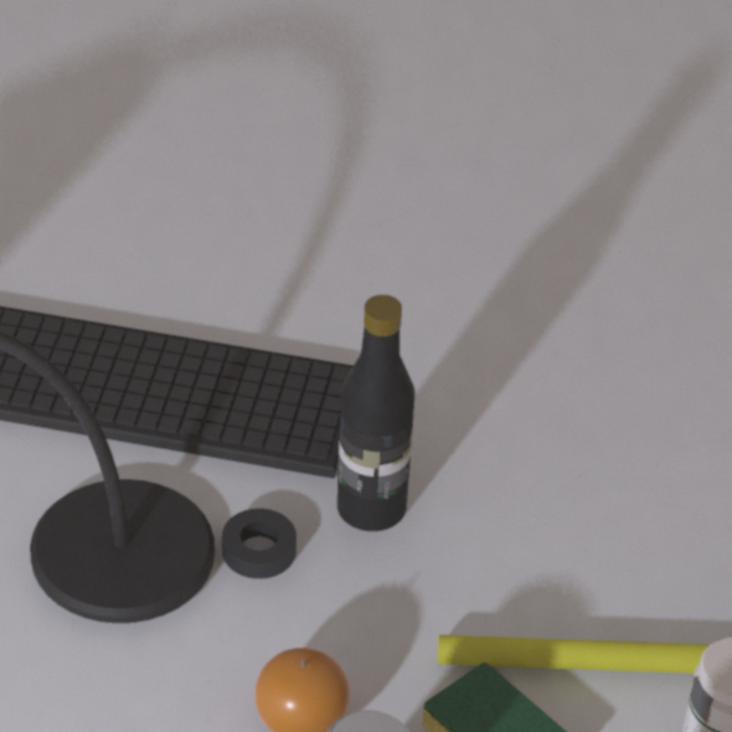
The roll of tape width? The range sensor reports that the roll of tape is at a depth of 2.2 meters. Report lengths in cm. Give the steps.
Depth = 220.0 cm (your figure)
Edge pixels: (222, 544), (295, 544)
Apparent span = 295 - 222 = 73 px
Focal length: about 2670 px
Physical span = depth * apparent span / focal length = 220.0 * 73 / 2670 = 6.0 cm
